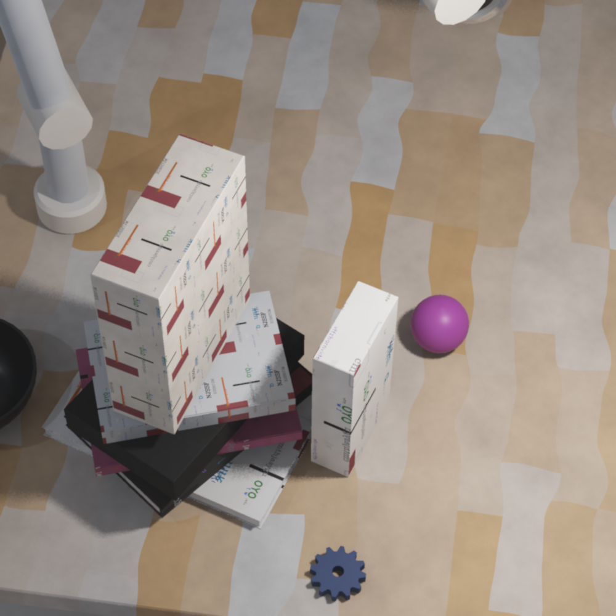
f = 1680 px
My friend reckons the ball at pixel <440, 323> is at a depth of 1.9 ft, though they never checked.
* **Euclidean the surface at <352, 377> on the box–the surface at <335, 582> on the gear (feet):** 0.7
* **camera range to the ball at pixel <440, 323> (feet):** 5.2
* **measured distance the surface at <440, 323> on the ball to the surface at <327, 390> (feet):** 0.6
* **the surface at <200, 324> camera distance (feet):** 4.7
